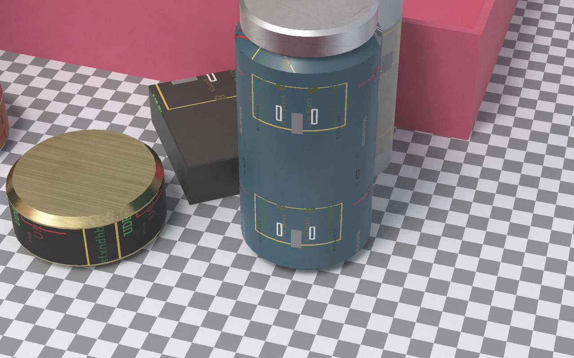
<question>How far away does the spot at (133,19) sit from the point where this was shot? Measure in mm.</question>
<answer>718</answer>
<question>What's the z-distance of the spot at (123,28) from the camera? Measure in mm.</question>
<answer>726</answer>
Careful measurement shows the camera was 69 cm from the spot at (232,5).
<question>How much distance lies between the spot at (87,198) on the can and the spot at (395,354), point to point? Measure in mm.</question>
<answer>180</answer>
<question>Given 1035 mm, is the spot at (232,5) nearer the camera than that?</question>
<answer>Yes</answer>
